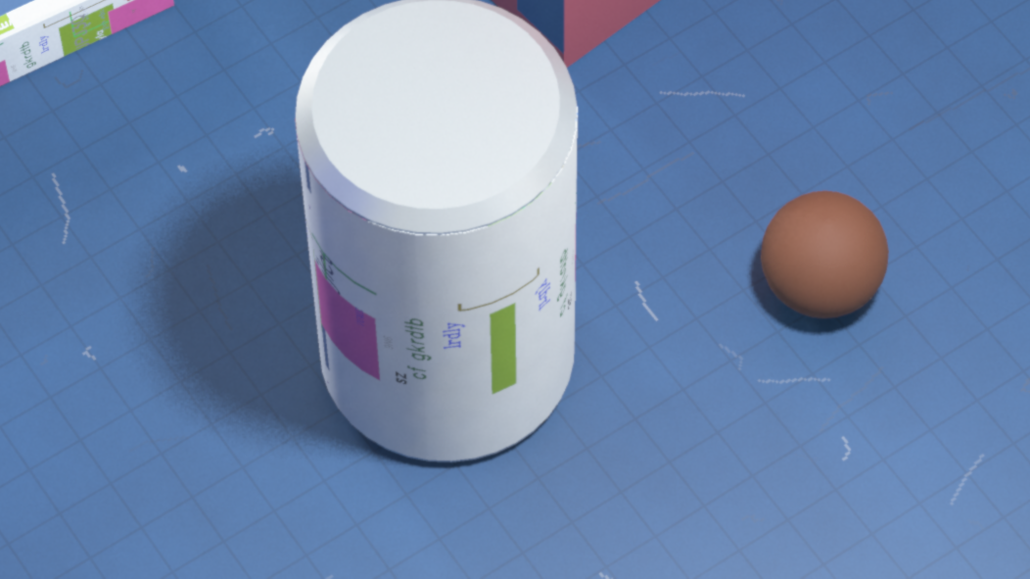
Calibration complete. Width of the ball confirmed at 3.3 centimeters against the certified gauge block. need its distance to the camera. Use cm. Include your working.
Actual span = 3.3 cm (from the question)
Edges: (761, 254), (888, 254)
Span in the image = 888 - 761 = 127 px
Focal length ≈ 3760 px
Distance = focal length * actual span / span in the image = 3760 * 3.3 / 127 = 97.7 cm
